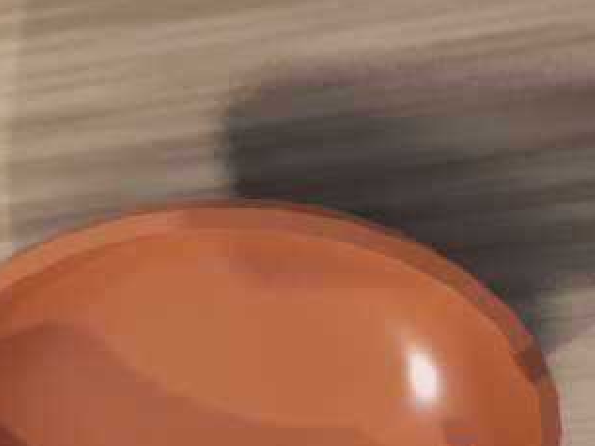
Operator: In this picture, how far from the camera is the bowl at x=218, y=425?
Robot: 157 millimeters.
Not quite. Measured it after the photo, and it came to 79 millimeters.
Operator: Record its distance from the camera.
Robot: 79 millimeters.
